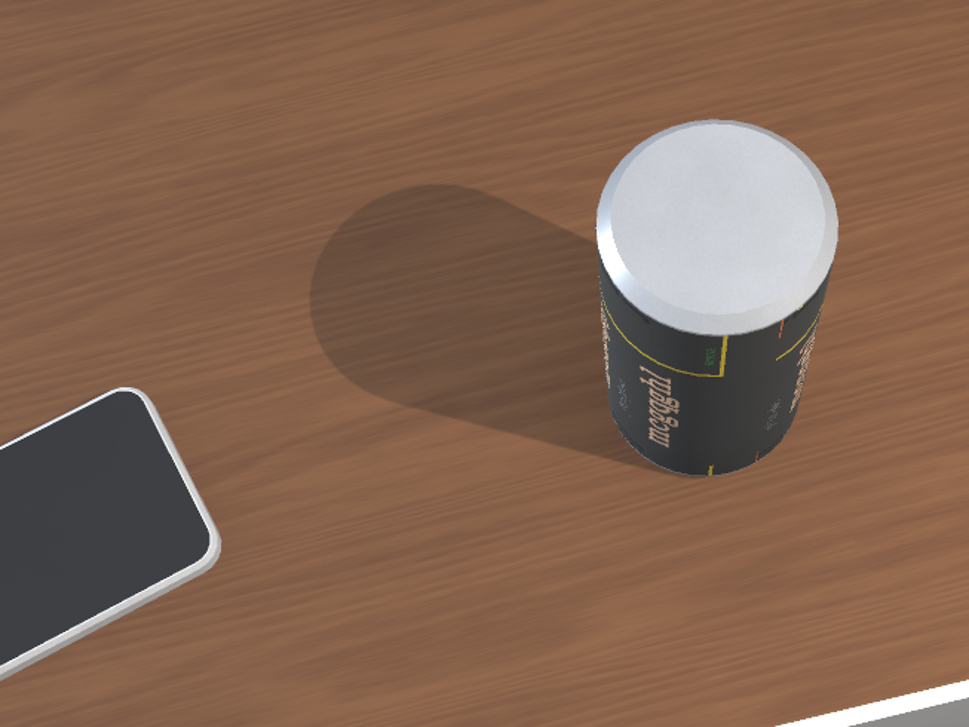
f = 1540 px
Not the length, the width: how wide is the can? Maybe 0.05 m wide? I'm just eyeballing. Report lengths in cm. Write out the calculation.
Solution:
Depth ≈ 42.2 cm
Opposite edges: (601, 298), (824, 298)
Span in the image = 824 − 601 = 223 px
True span = depth × span in the image ÷ focal length = 42.2 × 223 ÷ 1540 = 6.1 cm
